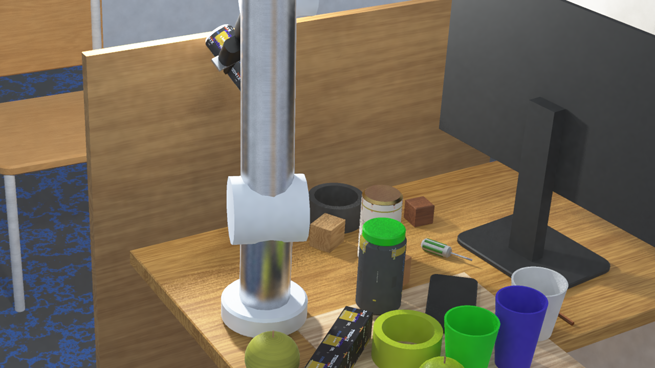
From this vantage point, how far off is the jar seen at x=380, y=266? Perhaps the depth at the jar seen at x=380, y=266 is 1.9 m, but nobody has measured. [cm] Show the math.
Actual size ≈ 14.9 cm
Edges: (377, 315), (385, 217)
Size in pixels = √((385 − 377)² + (315 − 217)²) = 98 px
Focal length ≈ 1200 px
Depth = focal length × actual size / size in pixels = 1200 × 14.9 / 98 = 182.4 cm
